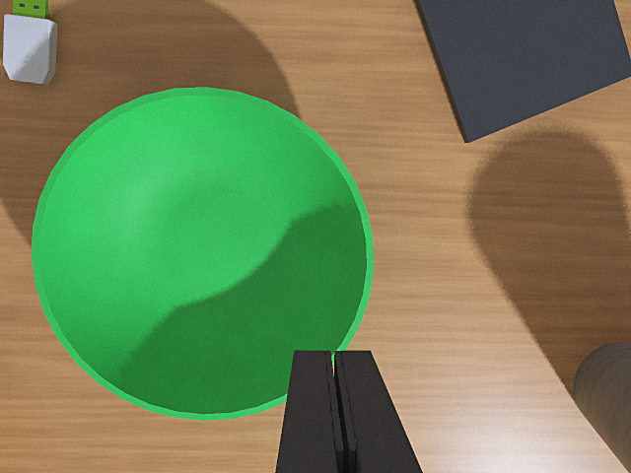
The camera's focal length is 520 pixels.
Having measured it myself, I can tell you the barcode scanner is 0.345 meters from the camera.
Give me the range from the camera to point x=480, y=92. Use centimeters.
24

